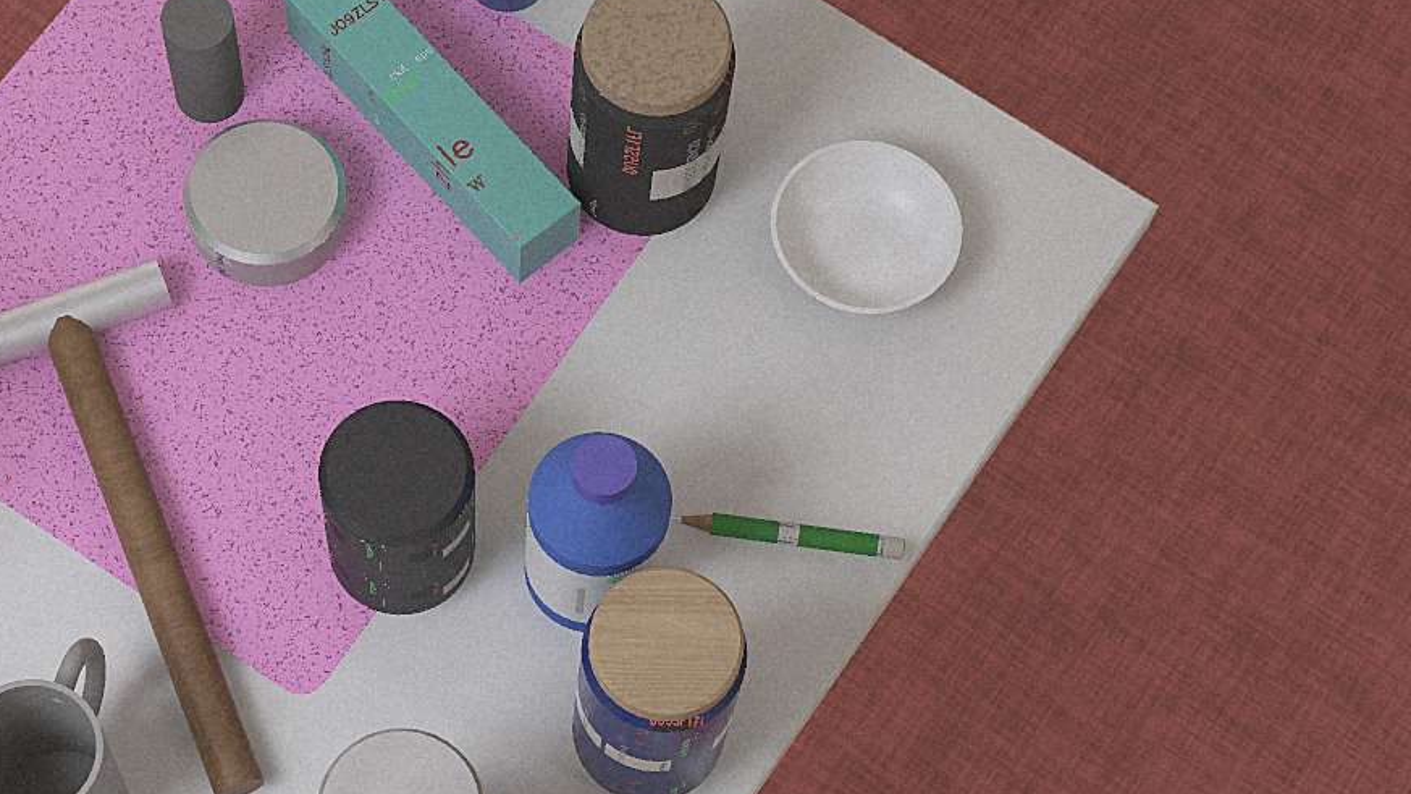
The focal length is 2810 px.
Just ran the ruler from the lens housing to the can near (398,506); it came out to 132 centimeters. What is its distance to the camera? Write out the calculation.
Distance from the camera = 132.0 cm (given)
So the depth is 132.0 cm.
